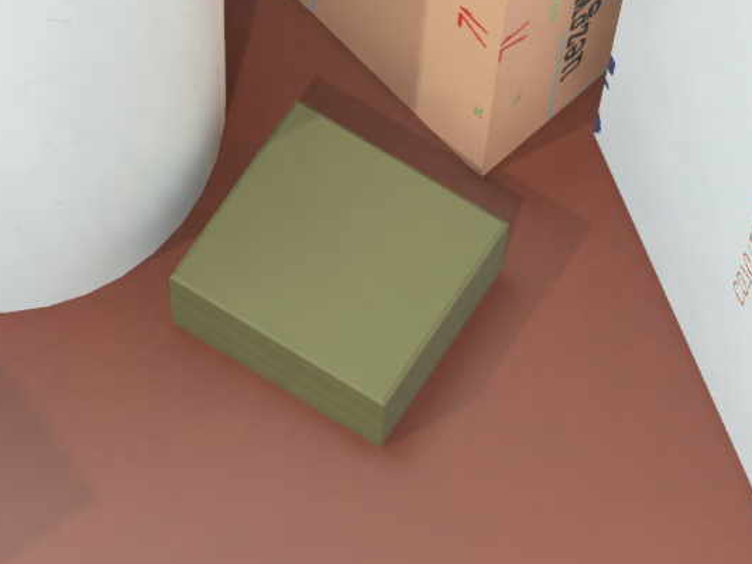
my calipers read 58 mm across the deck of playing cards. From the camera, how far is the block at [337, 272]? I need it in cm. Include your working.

True size ~ 3.7 cm
Edge pixels: (223, 202), (451, 340)
Size in the image = sqrt((451 - 223)**2 + (340 - 202)**2) = 267 px
Focal length ~ 3260 px
Depth = focal length * true size / size in the image = 3260 * 3.7 / 267 = 45.2 cm
